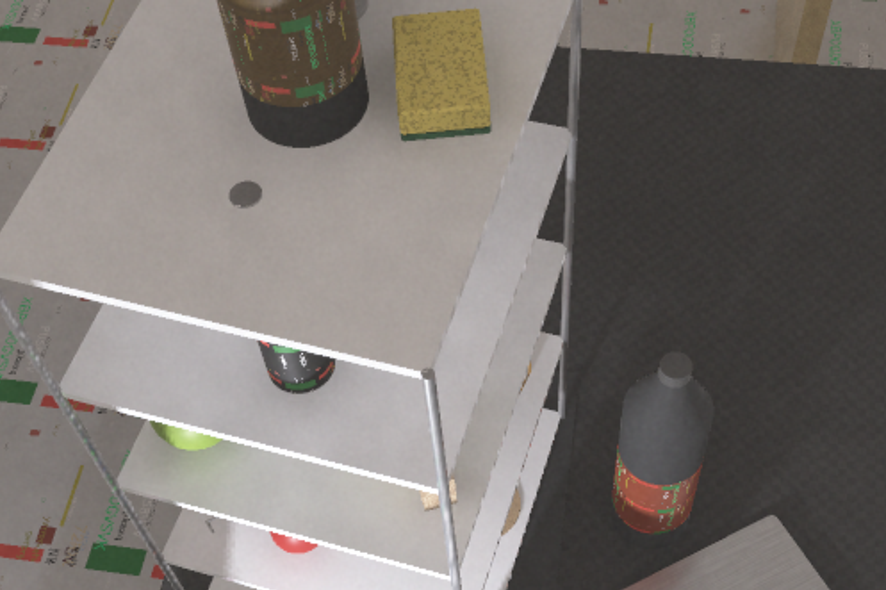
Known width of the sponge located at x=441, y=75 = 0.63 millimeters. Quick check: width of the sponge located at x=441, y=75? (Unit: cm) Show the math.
0.63 millimeters can't be right, so I'll go by the picture.
Depth ≈ 87.4 cm
Endpoints: (396, 78), (485, 70)
Size in the image = √((485 − 396)² + (78 − 70)²) = 89 px
Focal length ≈ 1270 px
Physical size = depth × size in the image / focal length = 87.4 × 89 / 1270 = 6.1 cm
